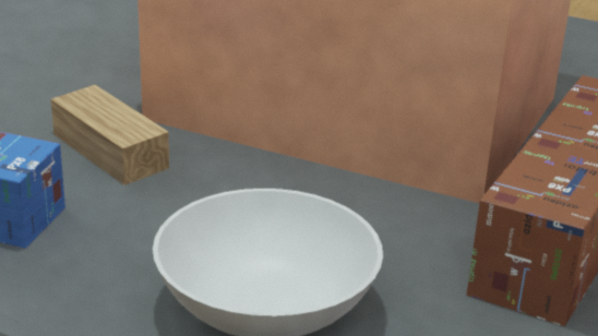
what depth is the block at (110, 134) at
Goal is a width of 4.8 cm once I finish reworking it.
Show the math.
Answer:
Real size ≈ 5.5 cm
Edges: (92, 161), (128, 106)
Size in the image = √((128 - 92)² + (161 - 106)²) = 66 px
Focal length ≈ 1200 px
Depth = focal length · real size / size in the image = 1200 · 5.5 / 66 = 100.0 cm
